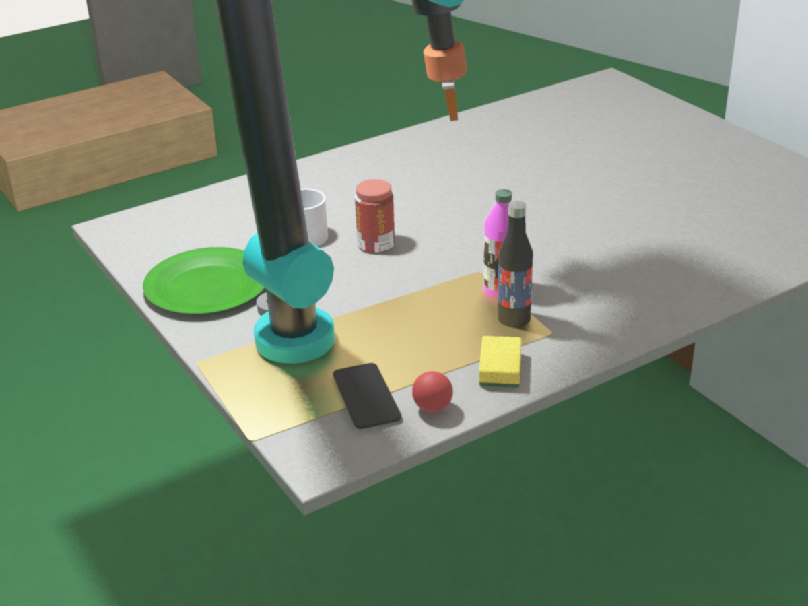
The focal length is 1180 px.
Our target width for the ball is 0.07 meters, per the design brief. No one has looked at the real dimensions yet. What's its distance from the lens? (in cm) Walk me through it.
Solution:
Physical size ≈ 6.4 cm
Endpoints: (412, 391), (452, 391)
Size in the image = 452 − 412 = 40 px
Distance from the camera = focal length × physical size / size in the image = 1180 × 6.4 / 40 = 188.8 cm
